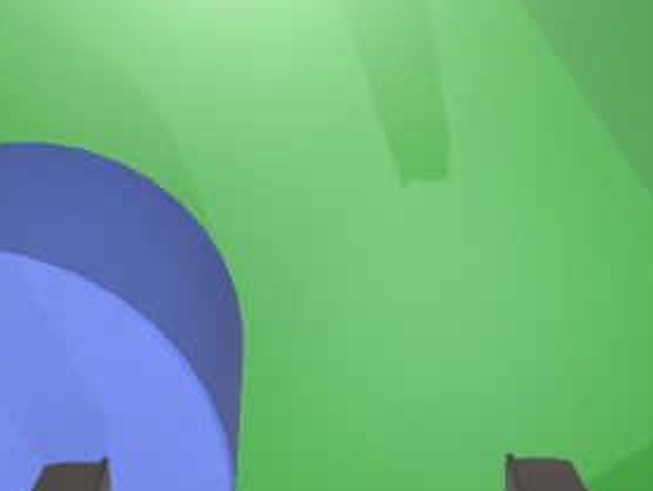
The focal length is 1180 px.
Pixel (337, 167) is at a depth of 16.6 cm.
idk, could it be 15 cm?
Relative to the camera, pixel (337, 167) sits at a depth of 16.6 cm.
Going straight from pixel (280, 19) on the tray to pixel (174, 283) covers 4 cm.
